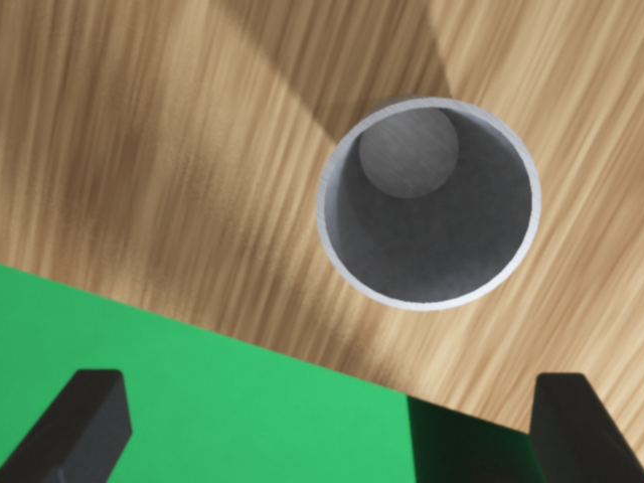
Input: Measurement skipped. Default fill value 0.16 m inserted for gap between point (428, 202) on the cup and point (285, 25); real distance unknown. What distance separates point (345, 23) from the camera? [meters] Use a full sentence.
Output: Relative to the camera, point (345, 23) sits at a depth of 0.282 m.
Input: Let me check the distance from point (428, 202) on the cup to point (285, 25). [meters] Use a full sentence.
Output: The 3D distance between point (428, 202) on the cup and point (285, 25) comes to 0.112 m.
